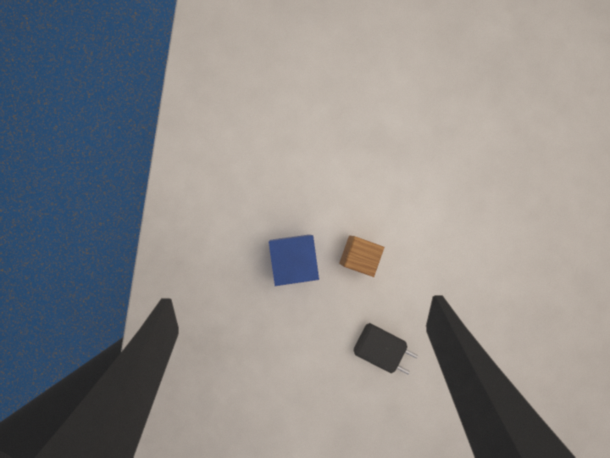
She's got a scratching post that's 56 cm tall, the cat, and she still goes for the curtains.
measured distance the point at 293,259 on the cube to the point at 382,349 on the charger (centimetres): 14
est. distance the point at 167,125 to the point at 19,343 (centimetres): 102
